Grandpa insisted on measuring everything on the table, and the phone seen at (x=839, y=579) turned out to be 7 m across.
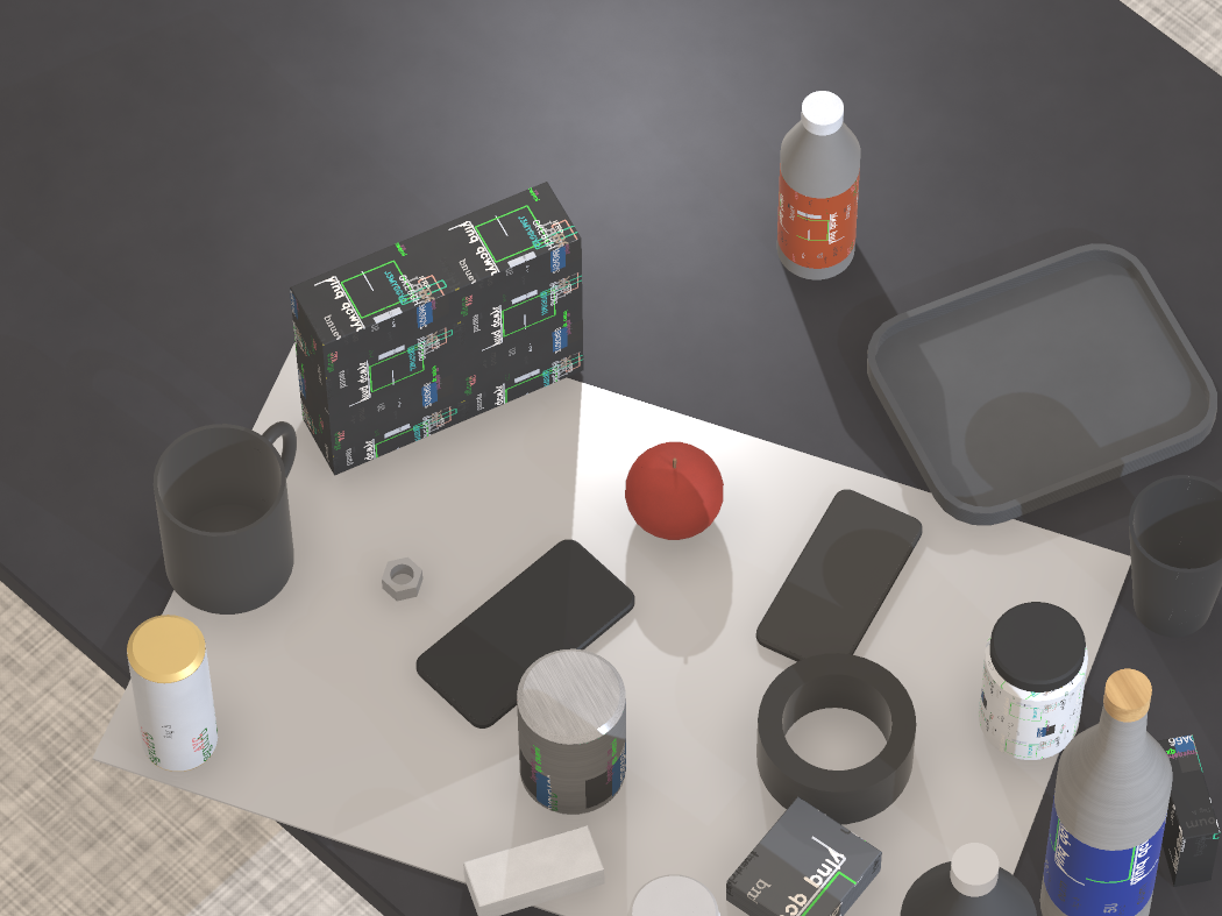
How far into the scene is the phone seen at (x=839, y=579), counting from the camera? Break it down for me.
7 m can't be right, so I'll go by the picture.
Physical size ≈ 6.8 cm
Opposite edges: (798, 558), (880, 605)
Size in the image = √((880 - 798)² + (605 - 558)²) = 95 px
Focal length ≈ 5410 px
Distance from the camera = focal length · physical size / size in the image = 5410 · 6.8 / 95 = 387.2 cm
